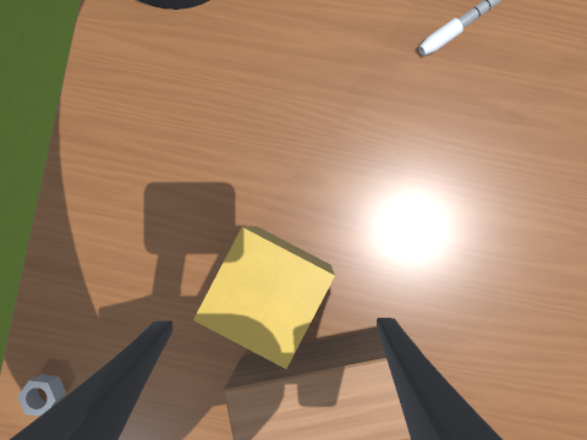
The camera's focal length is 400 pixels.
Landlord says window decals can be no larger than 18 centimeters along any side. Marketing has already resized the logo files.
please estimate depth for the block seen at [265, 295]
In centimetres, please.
18.9 cm.
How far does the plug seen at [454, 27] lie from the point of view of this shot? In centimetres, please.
22.5 cm.
